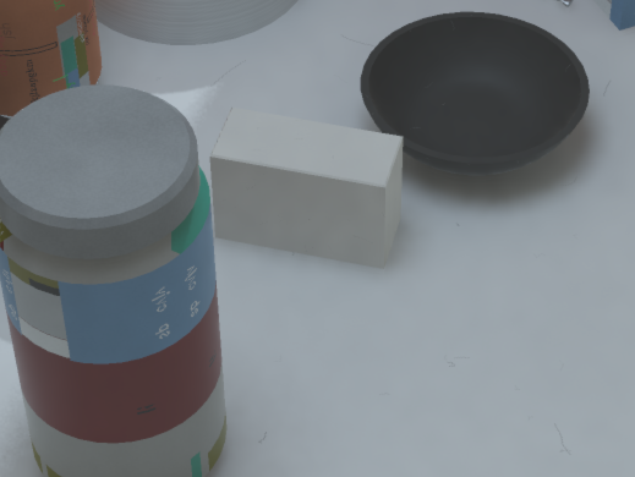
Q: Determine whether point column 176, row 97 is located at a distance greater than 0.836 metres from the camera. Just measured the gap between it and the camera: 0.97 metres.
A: yep
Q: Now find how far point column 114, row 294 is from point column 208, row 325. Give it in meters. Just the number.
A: 0.063
